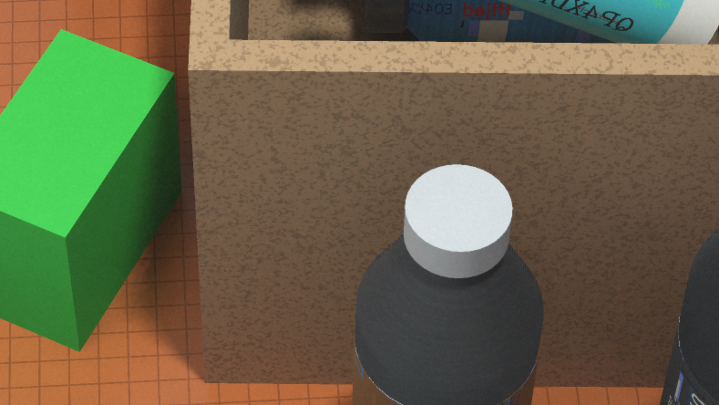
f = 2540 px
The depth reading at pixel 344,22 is 95.7 centimetres.
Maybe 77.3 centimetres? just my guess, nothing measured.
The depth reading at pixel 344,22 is 95.7 centimetres.
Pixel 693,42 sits 83.9 centimetres from the camera.
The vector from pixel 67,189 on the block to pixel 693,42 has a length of 21.1 centimetres.
